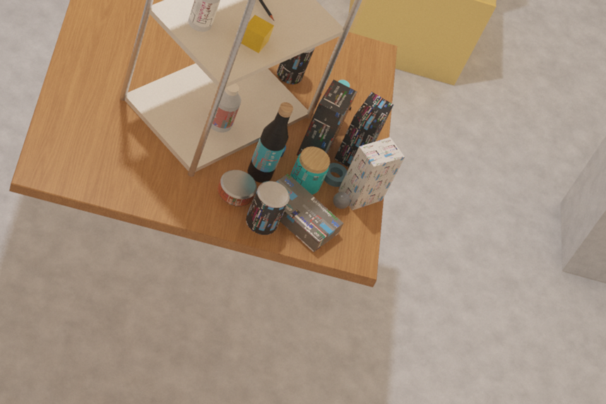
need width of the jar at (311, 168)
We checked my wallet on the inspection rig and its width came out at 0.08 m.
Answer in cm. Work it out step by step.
Distance: about 322.7 cm
Opposite edges: (296, 162), (325, 175)
Apparent size = sqrt((325 - 296)^2 + (175 - 162)^2) = 32 px
Focal length: about 1410 px
Real size = distance * apparent size / focal length = 322.7 * 32 / 1410 = 7.3 cm
